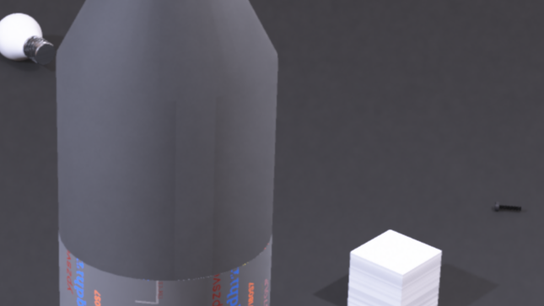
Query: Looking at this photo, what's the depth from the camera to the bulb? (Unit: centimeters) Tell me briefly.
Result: Roughly 130.2 cm from the viewpoint.
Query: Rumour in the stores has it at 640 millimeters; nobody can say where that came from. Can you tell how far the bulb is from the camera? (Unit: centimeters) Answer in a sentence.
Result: The depth is 130.2 cm.
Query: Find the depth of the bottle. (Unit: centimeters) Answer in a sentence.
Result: I'd estimate 71.6 cm.
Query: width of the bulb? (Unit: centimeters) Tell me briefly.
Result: Maybe 3.1 cm.
